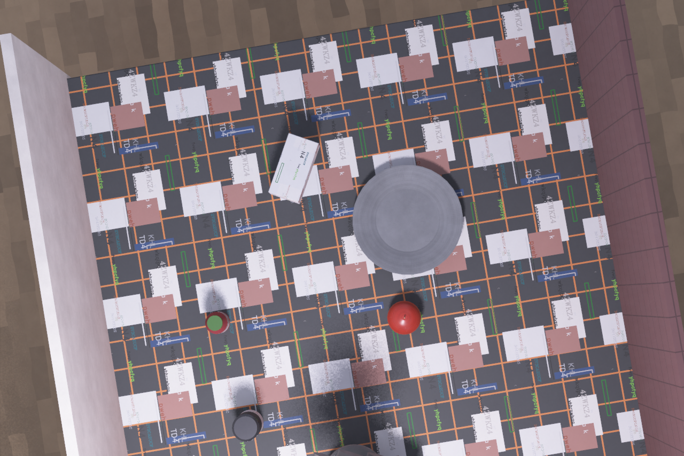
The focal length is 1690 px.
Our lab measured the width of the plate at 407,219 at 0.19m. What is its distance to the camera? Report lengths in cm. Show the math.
Physical size = 19.0 cm (from the question)
Opposite edges: (352, 219), (462, 219)
Apparent size = 462 - 352 = 110 px
Distance from the camera = focal length * physical size / apparent size = 1690 * 19.0 / 110 = 291.9 cm
